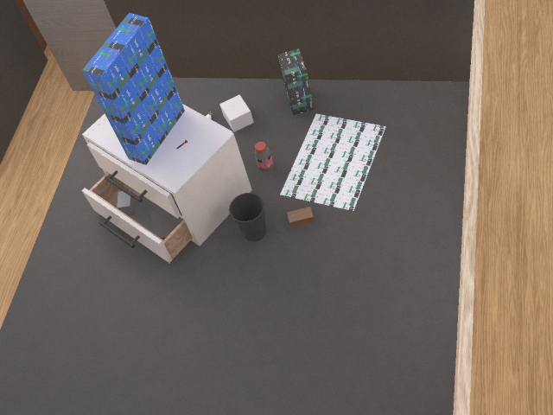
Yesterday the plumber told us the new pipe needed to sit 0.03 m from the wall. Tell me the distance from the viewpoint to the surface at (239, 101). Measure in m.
2.24 m.

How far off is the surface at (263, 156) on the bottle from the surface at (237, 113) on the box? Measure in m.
0.2 m.

